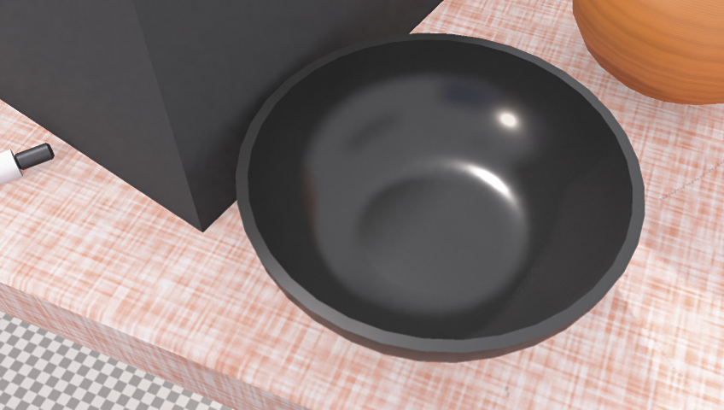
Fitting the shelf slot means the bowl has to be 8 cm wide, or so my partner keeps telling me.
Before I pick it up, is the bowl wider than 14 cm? no
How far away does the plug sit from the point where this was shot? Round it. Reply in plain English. Roughly 23 cm.
